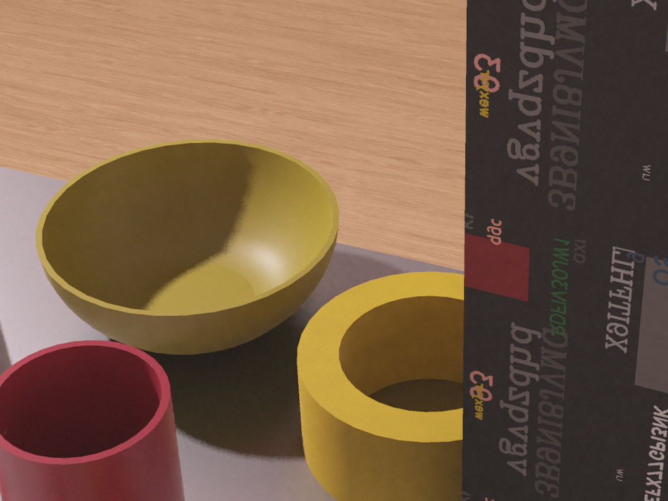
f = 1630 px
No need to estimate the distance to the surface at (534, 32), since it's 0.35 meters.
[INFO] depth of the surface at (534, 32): 0.35 meters
